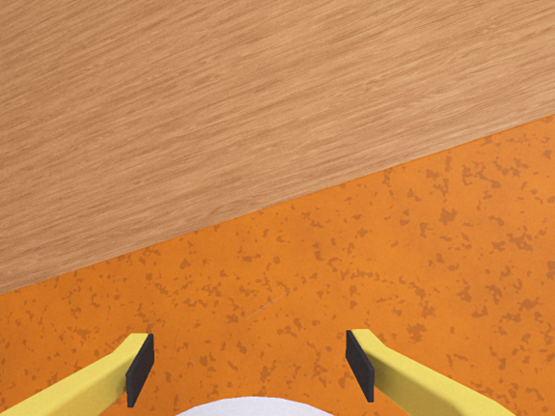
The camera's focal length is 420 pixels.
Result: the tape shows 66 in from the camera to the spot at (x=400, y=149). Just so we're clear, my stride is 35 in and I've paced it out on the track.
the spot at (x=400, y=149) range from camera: 66 in
